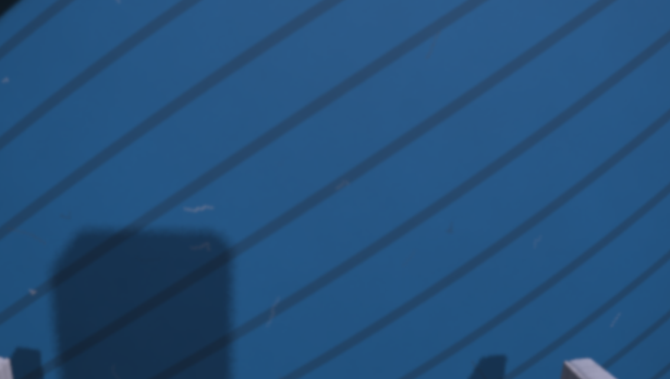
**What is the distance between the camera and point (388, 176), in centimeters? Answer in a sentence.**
The scene depth at point (388, 176) is 11.3 cm.

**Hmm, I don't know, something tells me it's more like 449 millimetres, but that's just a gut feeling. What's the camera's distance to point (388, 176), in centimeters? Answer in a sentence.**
The distance from the camera to point (388, 176) is 11.3 cm.

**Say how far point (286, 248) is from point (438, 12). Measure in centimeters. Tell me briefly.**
Straight-line distance, point (286, 248) to point (438, 12): 5.5 cm.

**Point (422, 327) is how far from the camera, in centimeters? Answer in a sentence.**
The z-distance from the camera to point (422, 327) is 12 cm.

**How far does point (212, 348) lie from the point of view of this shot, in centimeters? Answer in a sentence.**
Relative to the camera, point (212, 348) sits at a depth of 11.6 cm.

